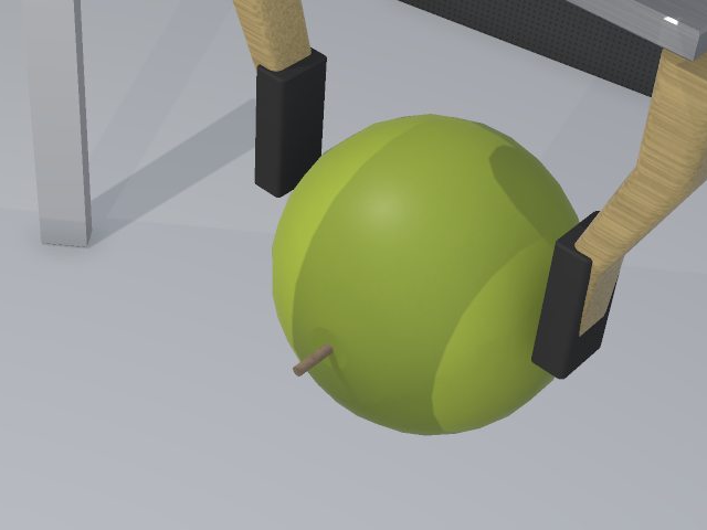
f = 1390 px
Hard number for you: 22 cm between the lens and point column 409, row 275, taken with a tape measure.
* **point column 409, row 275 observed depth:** 22 cm.
